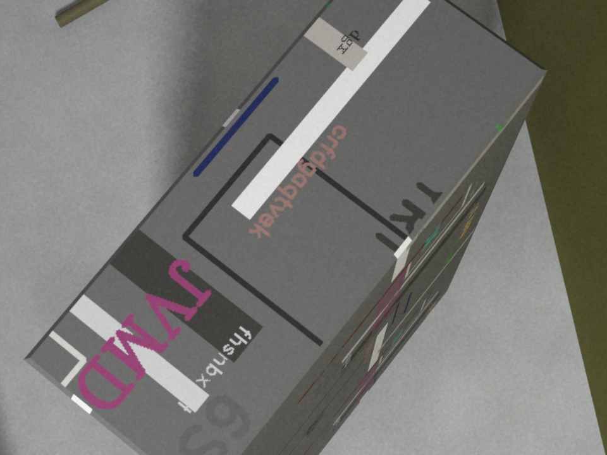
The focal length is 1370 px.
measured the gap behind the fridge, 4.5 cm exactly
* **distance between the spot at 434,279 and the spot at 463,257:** 7.6 cm
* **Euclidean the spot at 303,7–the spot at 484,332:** 11.2 cm
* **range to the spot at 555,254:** 39.2 cm
